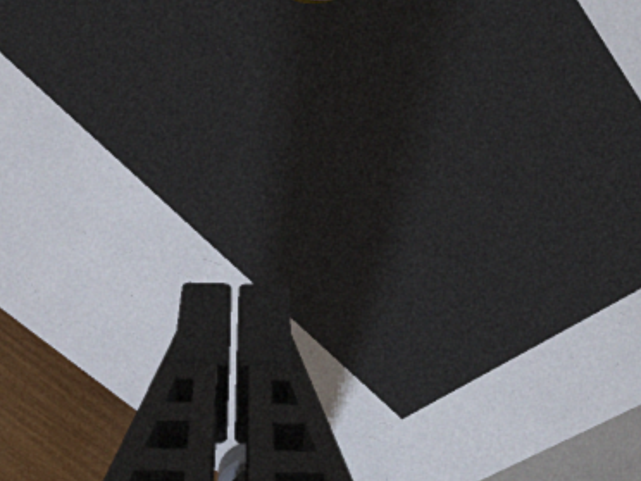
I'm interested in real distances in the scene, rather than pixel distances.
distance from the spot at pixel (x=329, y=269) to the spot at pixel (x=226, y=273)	80 mm
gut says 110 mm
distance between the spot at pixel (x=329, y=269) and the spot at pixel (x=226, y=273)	80 mm
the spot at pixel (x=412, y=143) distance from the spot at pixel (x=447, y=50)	68 mm
